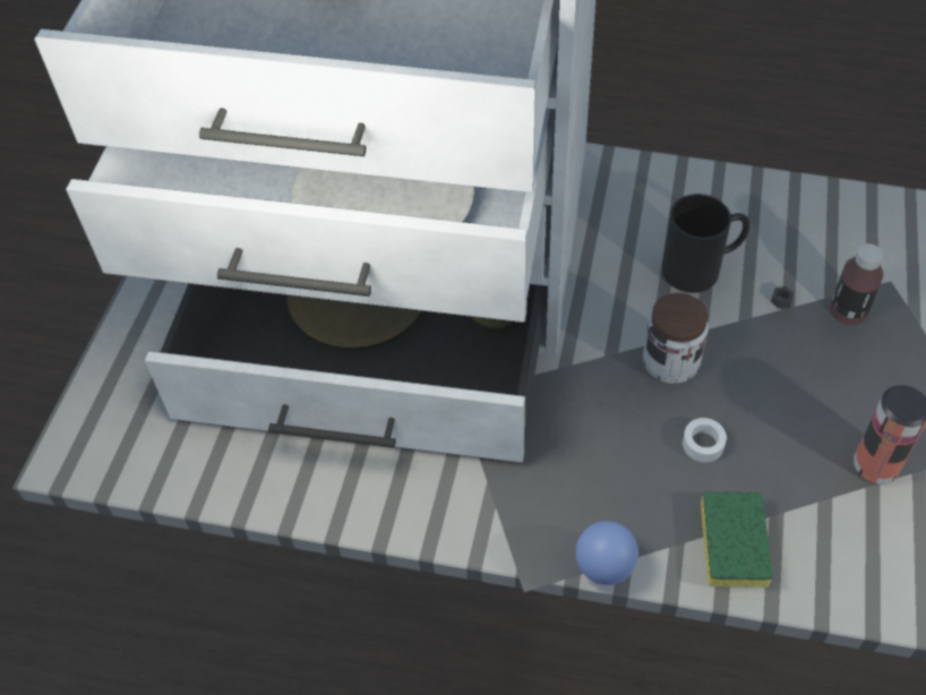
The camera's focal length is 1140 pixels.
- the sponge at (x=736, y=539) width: 6.9 cm
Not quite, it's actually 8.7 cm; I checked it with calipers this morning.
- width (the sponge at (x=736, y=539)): 8.7 cm
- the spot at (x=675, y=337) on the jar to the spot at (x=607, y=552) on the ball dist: 34.3 cm
